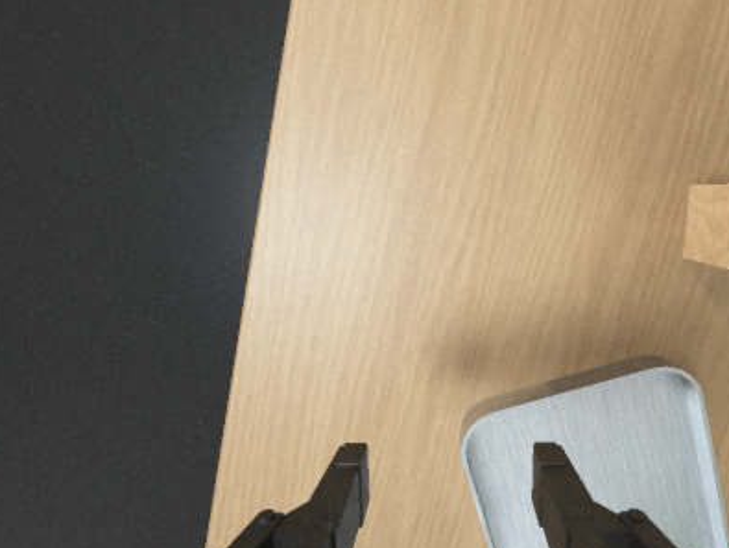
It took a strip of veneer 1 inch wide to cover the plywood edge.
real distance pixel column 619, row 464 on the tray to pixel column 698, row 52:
9.9 inches.
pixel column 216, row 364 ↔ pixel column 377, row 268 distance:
34 inches.
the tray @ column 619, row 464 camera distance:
10.5 inches.
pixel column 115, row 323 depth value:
42.1 inches.
